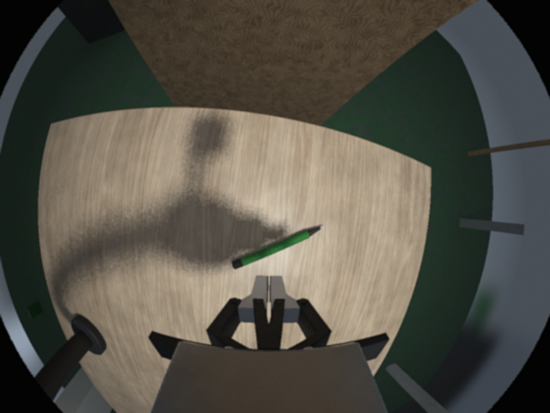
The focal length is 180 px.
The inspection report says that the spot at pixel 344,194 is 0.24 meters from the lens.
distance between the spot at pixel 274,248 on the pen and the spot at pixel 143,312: 0.23 meters
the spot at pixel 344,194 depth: 0.24 meters
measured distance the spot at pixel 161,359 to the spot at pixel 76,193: 0.32 meters
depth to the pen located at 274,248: 0.22 meters
